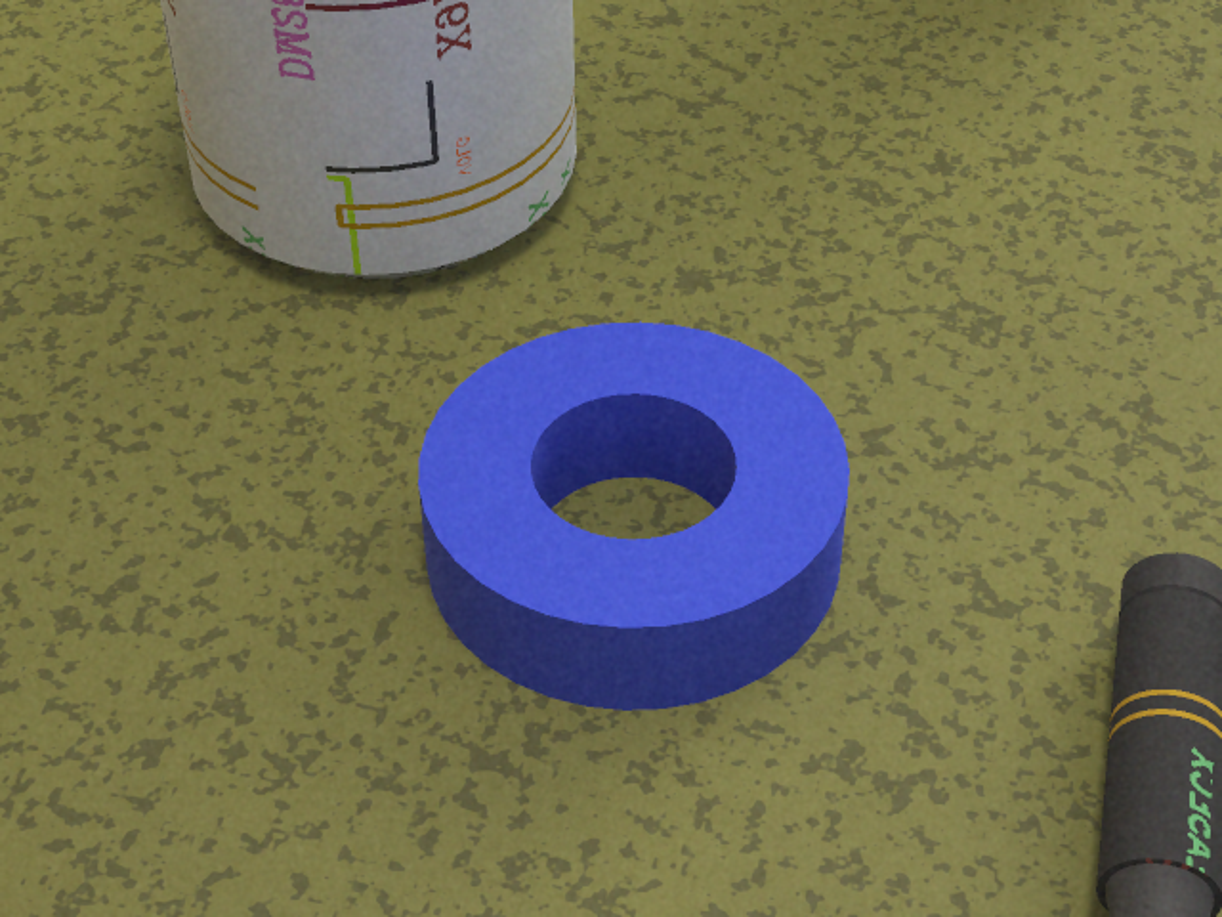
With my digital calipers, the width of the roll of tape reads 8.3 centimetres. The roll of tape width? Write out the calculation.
True span ≈ 8.3 cm (your figure)
So the width is 8.3 cm.
